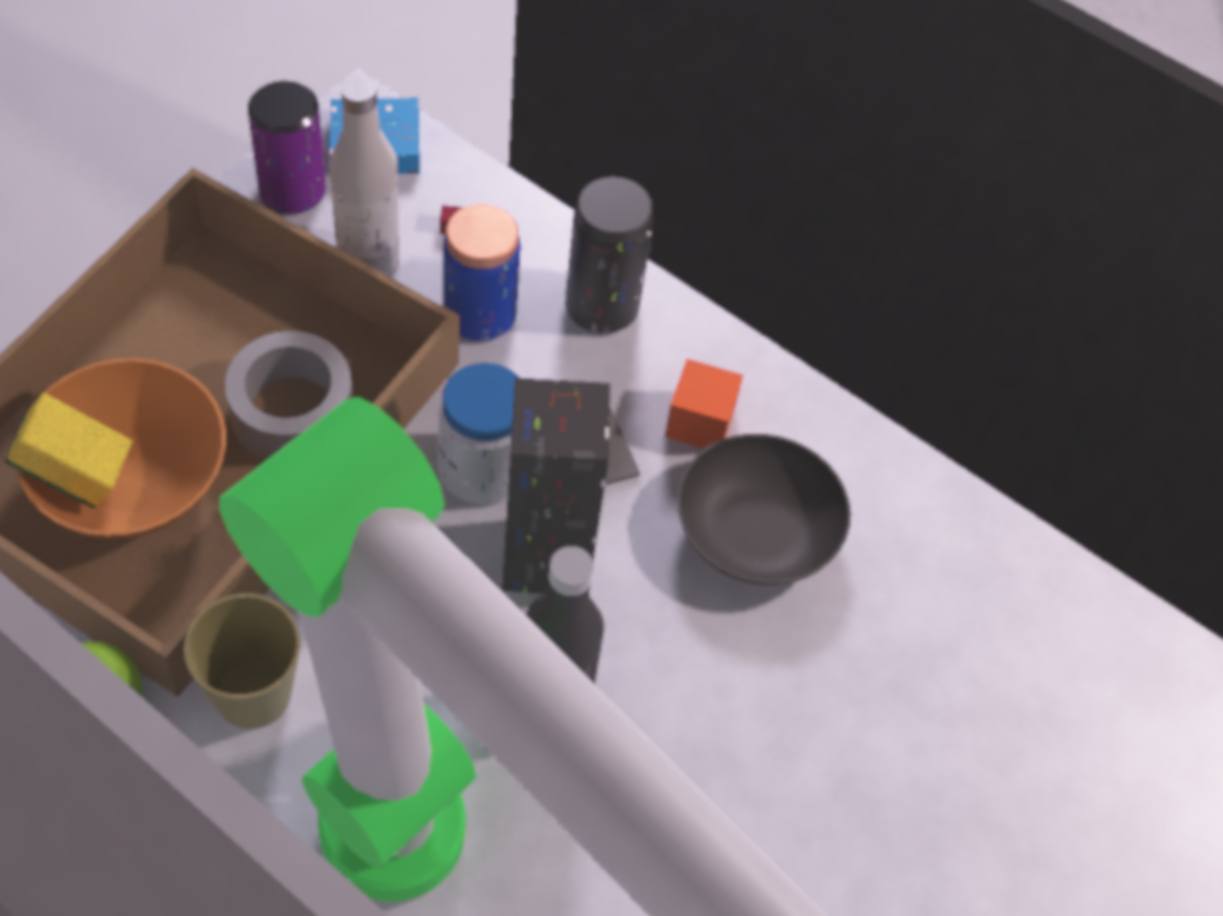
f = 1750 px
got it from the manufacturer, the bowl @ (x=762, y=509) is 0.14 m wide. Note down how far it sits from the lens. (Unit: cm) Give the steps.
Real span = 14.0 cm (as stated)
Edges: (677, 509), (849, 509)
Span in pixels = 849 - 677 = 172 px
Depth = focal length · real span / span in pixels = 1750 · 14.0 / 172 = 142.4 cm
